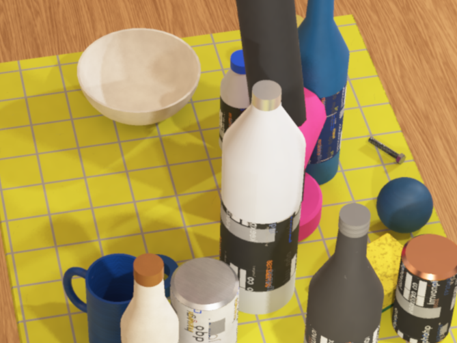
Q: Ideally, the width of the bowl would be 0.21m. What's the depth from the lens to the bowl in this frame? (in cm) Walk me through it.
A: Real size ≈ 15.5 cm
Edges: (78, 76), (199, 76)
Size in the image = 199 - 78 = 121 px
Focal length ≈ 1660 px
Depth = focal length * real size / size in the image = 1660 * 15.5 / 121 = 212.6 cm
